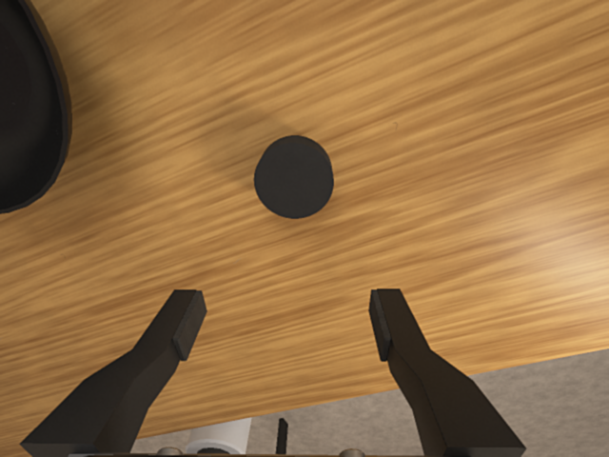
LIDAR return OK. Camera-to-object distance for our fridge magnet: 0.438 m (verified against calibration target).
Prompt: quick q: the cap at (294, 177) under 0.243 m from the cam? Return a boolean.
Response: true

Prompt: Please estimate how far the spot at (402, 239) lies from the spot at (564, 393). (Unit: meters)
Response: 2.097

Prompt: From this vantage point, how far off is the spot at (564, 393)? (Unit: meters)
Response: 1.587

